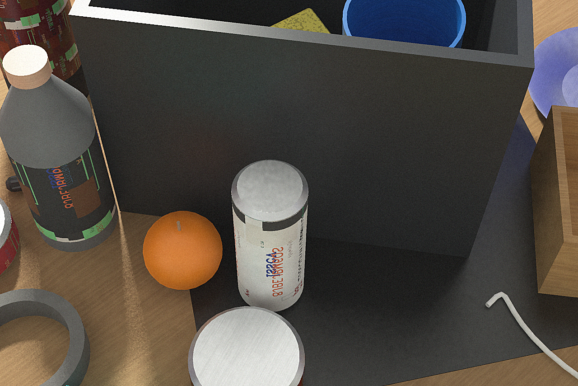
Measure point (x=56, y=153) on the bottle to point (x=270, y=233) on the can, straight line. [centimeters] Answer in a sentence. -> From point (x=56, y=153) on the bottle to point (x=270, y=233) on the can it is 16.6 centimeters.
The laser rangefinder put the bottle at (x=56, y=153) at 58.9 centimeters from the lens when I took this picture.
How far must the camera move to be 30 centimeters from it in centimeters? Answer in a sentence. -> That comes to 28.9 centimeters.
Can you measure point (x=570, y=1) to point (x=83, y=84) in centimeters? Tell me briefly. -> Straight-line distance, point (x=570, y=1) to point (x=83, y=84): 51.8 centimeters.
